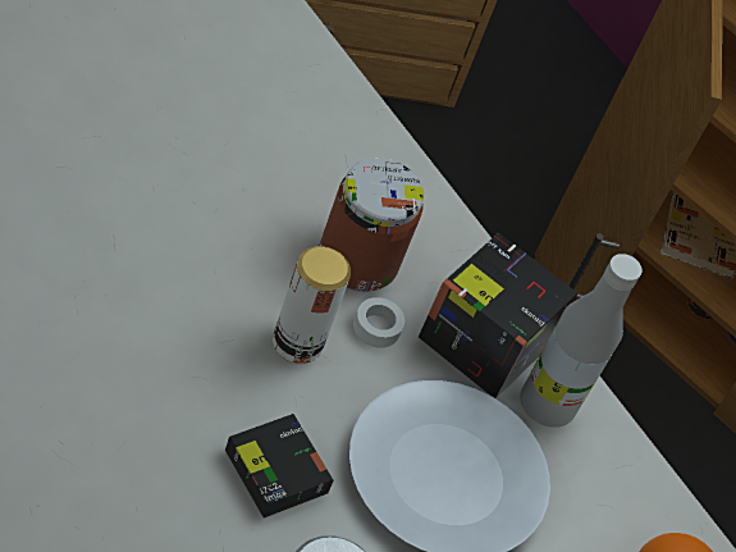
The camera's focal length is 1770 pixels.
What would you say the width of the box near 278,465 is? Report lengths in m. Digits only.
0.08
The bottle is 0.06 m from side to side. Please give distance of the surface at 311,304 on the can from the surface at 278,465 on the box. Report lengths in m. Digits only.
0.16
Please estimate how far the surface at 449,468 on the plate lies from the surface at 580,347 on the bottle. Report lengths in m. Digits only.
0.18
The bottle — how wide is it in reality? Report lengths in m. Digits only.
0.06
